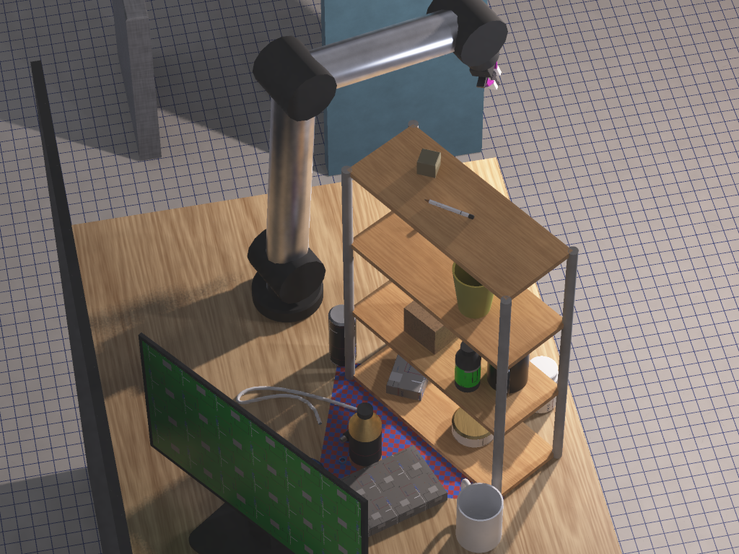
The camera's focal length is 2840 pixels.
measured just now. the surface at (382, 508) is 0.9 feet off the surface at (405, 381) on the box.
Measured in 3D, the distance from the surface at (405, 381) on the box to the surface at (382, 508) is 0.9 feet.
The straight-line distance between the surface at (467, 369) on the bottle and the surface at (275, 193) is 1.6 feet.
